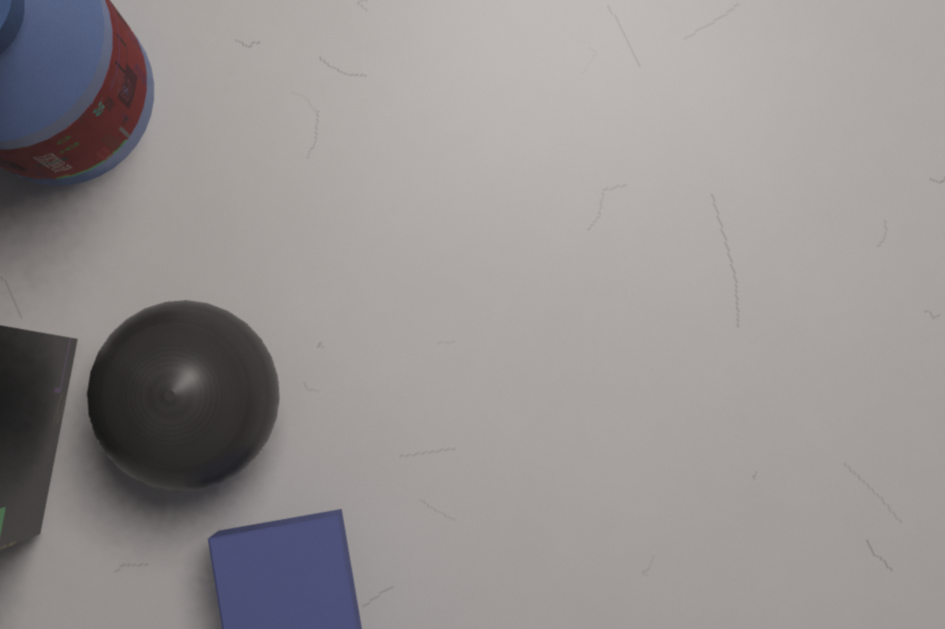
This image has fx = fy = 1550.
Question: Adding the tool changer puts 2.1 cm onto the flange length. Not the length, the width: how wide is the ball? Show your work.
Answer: Depth ≈ 45.0 cm
Opposite edges: (115, 464), (250, 328)
Apparent size = sqrt((250 - 115)^2 + (464 - 328)^2) = 192 px
Actual size = depth * apparent size / focal length = 45.0 * 192 / 1550 = 5.6 cm
